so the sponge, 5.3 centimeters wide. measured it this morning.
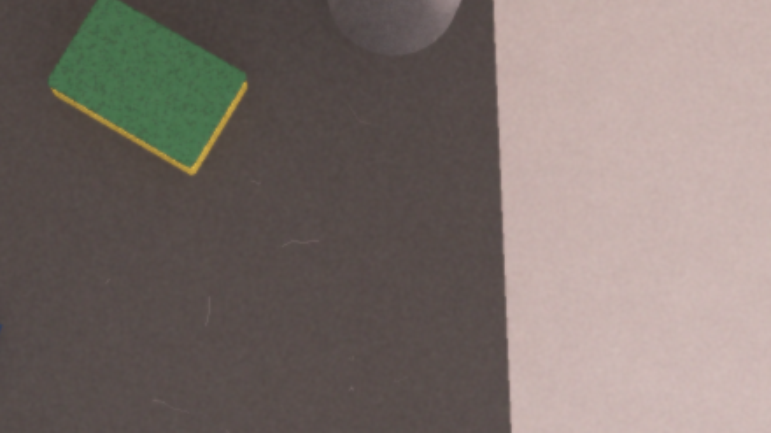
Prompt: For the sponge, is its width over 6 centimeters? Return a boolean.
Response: false

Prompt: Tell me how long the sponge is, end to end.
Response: 8.2 centimeters

